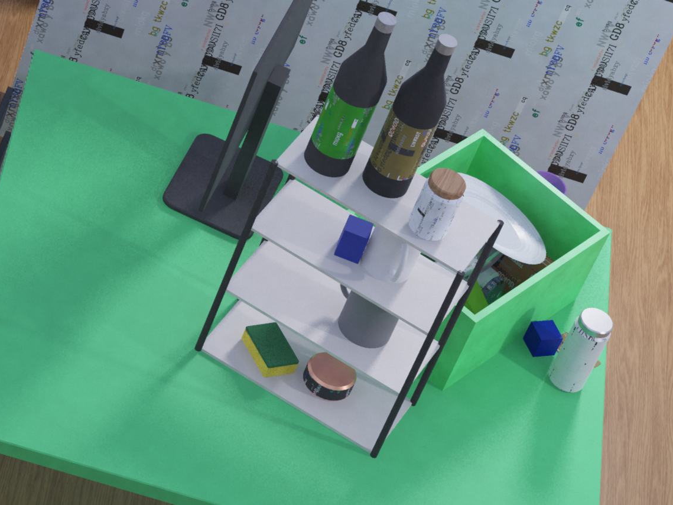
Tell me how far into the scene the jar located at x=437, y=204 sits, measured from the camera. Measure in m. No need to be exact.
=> 4.8 meters
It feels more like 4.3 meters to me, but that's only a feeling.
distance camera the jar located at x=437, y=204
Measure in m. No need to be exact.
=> 4.8 meters
